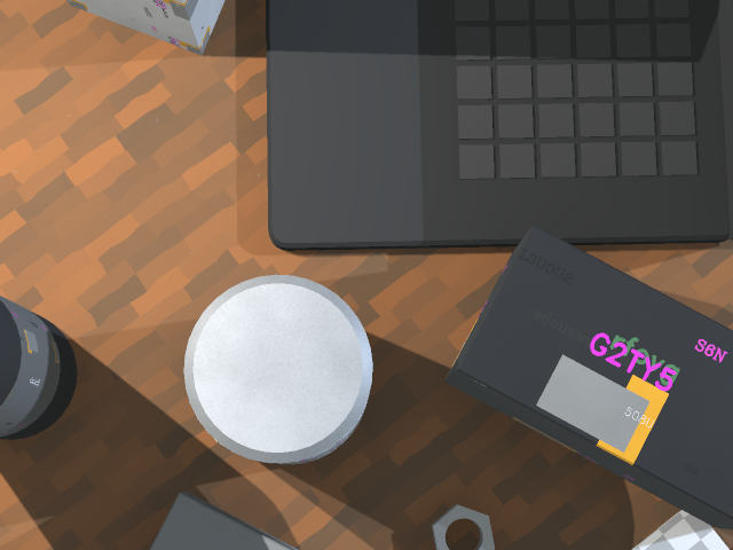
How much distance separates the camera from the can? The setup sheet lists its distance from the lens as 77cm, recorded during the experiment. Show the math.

Depth = 77.0 cm, as given
There's nothing to calculate: the depth is 77.0 cm.
